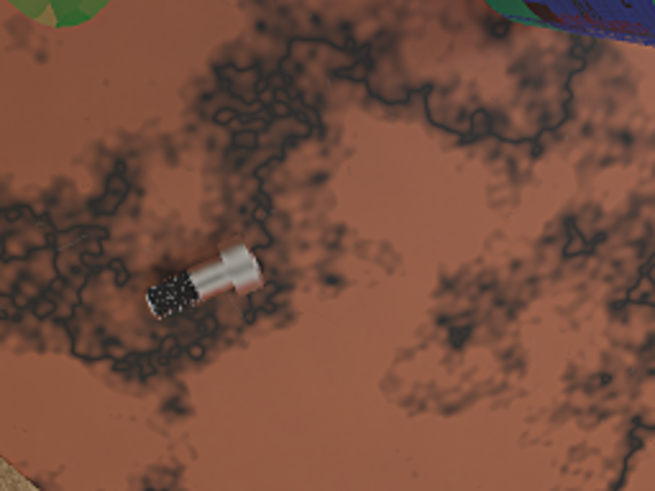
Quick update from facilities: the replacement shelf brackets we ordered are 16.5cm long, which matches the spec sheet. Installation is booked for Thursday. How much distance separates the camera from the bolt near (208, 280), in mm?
The z-distance from the camera to the bolt near (208, 280) is 274 mm.

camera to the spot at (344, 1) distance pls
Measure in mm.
Along the camera's viewing axis, the spot at (344, 1) is 272 mm out.

